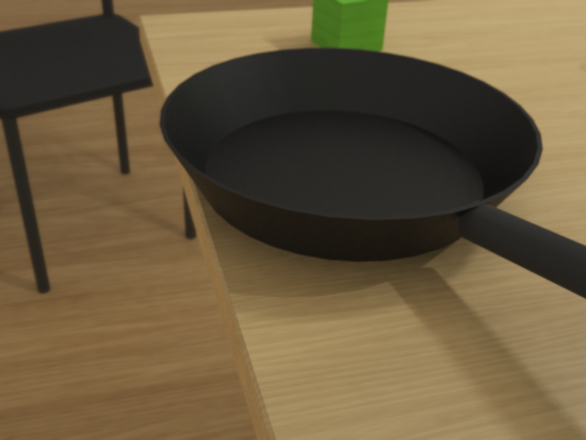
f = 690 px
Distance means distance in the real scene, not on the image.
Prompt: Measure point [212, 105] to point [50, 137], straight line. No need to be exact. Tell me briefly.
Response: Around 181 cm, point to point.

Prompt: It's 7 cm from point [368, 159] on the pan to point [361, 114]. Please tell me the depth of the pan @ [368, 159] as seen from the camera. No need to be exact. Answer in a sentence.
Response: That's 47 cm.

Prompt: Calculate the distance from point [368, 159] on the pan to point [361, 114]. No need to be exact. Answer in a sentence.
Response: I get 7 cm.

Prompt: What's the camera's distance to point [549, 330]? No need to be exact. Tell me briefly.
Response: Depth: 34 cm.

